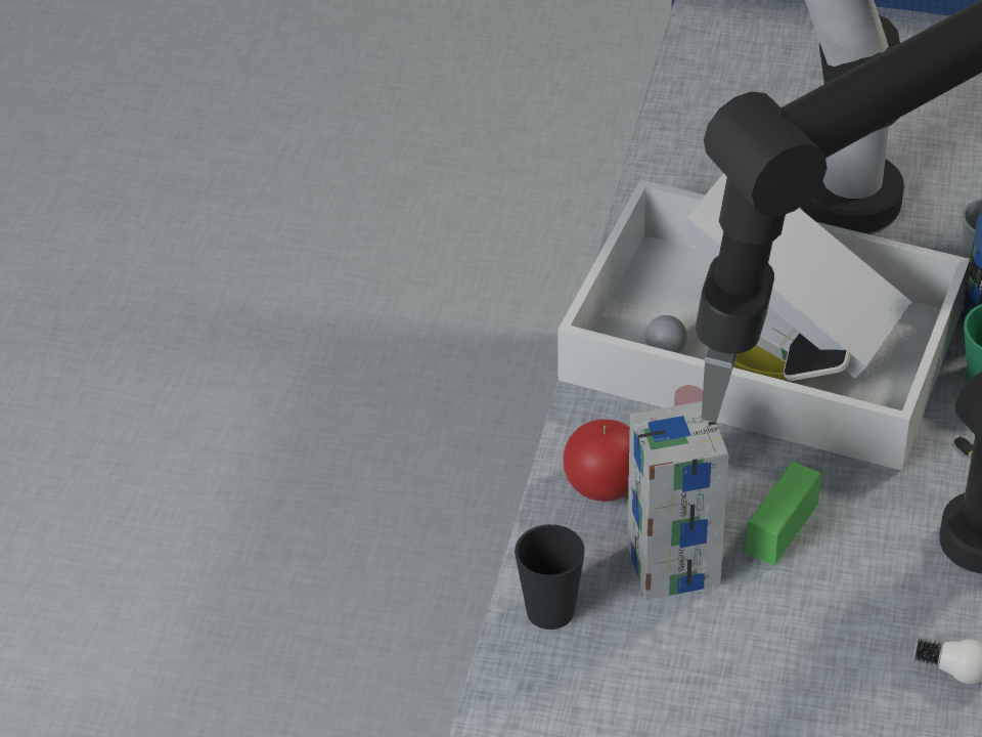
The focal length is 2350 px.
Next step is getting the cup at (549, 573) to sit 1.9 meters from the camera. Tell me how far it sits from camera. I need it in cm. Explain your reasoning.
True span ≈ 5.9 cm
Endpoints: (520, 582), (581, 570)
Span in pixels = √((581 − 520)² + (582 − 570)²) = 62 px
Depth = focal length × true span ÷ span in pixels = 2350 × 5.9 ÷ 62 = 223.6 cm
